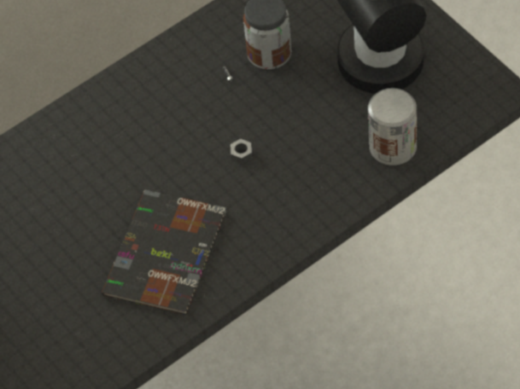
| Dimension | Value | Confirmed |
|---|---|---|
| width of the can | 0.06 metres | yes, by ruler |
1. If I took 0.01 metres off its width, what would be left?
0.05 metres.
